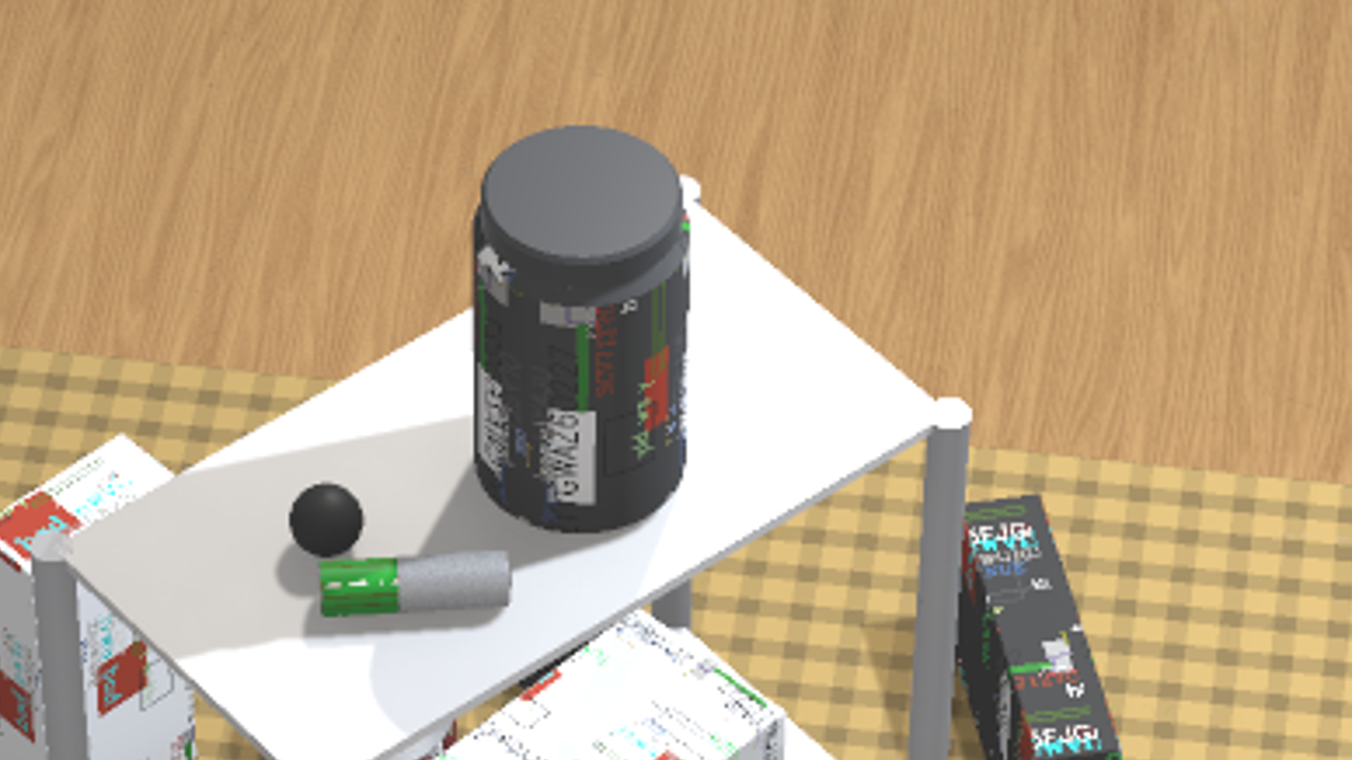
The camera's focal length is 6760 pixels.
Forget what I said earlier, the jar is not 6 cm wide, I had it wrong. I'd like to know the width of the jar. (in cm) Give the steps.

Distance from the camera ≈ 248.0 cm
Opposite edges: (475, 329), (688, 329)
Span in the image = 688 − 475 = 213 px
Physical span = distance from the camera × span in the image ÷ focal length = 248.0 × 213 ÷ 6760 = 7.8 cm
